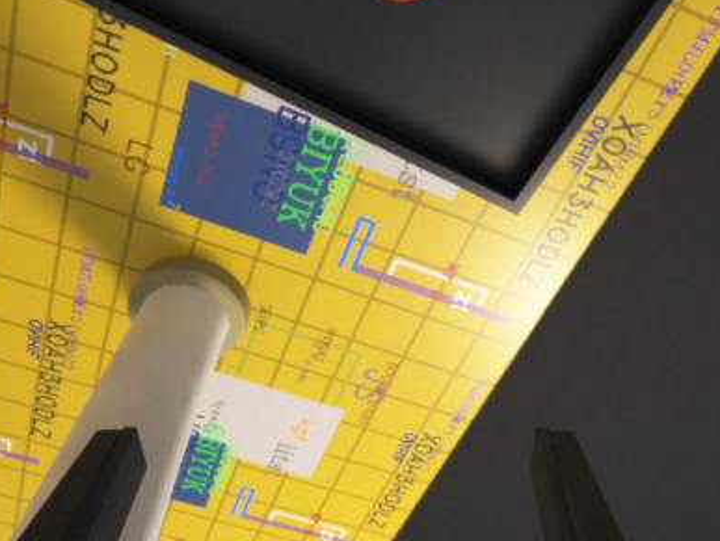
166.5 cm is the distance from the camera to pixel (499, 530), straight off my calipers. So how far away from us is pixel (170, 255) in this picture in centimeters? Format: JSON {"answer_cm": 51.7}
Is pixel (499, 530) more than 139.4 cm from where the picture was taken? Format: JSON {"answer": true}
